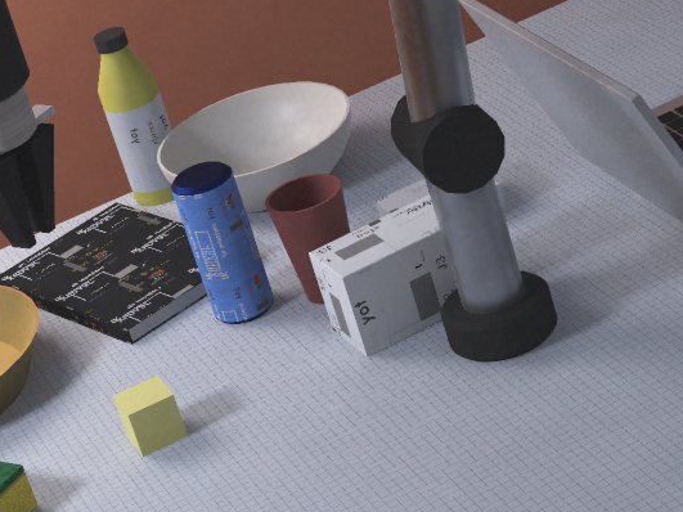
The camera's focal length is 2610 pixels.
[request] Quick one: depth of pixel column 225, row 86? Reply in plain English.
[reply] The z-distance from the camera to pixel column 225, row 86 is 2.81 m.
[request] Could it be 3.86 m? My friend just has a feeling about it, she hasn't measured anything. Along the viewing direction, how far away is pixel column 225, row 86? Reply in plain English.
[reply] Along the camera's viewing axis, pixel column 225, row 86 is 2.81 m out.
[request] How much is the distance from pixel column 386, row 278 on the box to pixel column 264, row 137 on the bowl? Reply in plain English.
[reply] The direct distance between pixel column 386, row 278 on the box and pixel column 264, row 137 on the bowl works out to 0.43 m.
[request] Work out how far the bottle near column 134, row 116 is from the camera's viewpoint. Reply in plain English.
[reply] The distance between the lens and the bottle near column 134, row 116 is 2.42 m.
